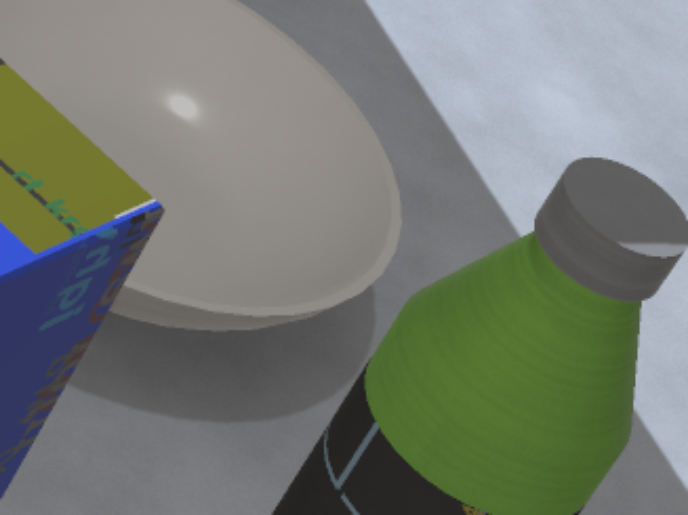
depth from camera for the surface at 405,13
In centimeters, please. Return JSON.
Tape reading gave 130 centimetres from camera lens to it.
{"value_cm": 130}

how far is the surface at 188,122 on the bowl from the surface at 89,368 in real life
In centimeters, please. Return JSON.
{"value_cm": 12.9}

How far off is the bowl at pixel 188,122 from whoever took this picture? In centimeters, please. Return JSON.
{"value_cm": 116.8}

